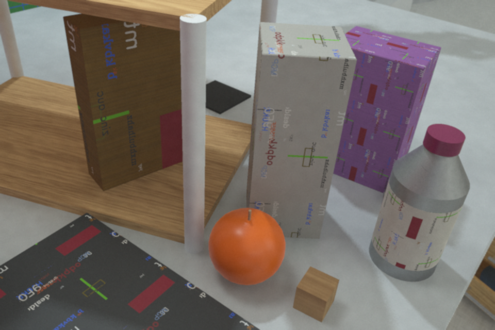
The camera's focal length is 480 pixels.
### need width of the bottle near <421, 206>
~62 mm

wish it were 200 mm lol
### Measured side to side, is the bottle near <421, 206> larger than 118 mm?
no

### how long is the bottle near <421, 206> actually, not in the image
~150 mm

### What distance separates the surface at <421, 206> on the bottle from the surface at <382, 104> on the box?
~141 mm

